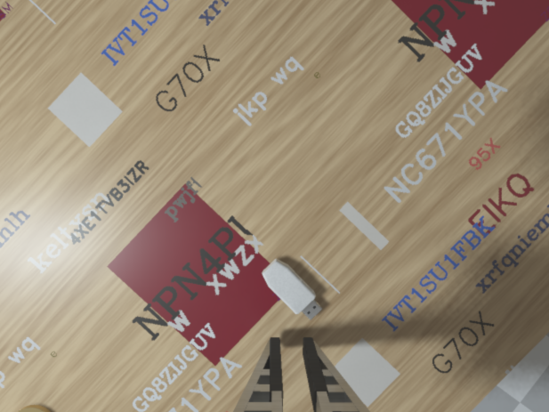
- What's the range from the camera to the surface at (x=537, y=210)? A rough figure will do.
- 5 inches.
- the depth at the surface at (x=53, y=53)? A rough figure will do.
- 5 inches.
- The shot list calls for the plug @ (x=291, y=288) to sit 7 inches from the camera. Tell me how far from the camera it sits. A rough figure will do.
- 5 inches.
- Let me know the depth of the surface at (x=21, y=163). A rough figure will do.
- 5 inches.
